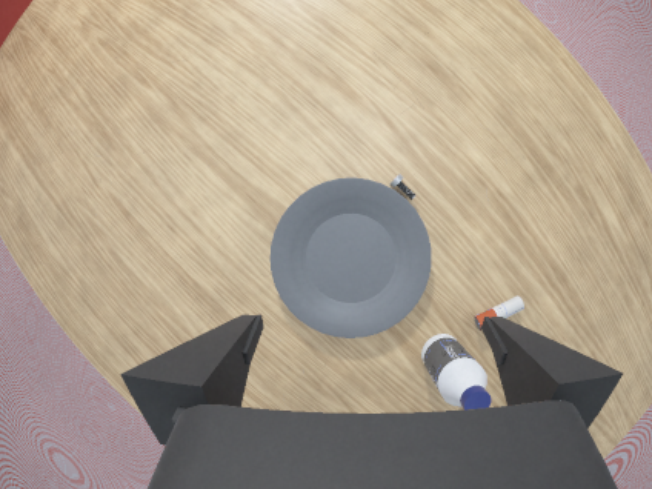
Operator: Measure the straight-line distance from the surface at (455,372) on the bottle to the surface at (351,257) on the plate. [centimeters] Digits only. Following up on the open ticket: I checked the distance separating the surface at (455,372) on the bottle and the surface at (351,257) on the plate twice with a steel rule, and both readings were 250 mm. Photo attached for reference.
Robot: 25
